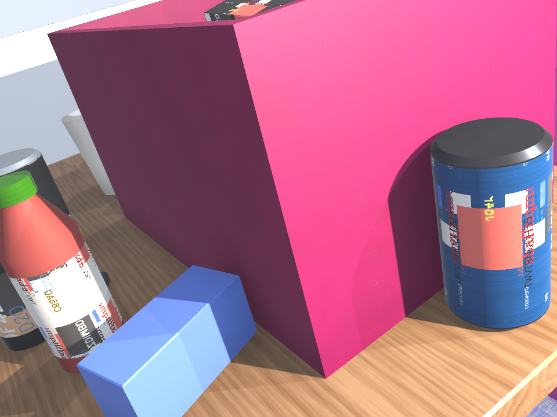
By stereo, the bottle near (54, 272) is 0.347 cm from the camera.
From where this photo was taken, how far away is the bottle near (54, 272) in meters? It looks closer to 0.347 metres, so I'd double-check that 0.347 cm.
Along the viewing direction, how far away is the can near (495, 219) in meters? 0.285 metres.
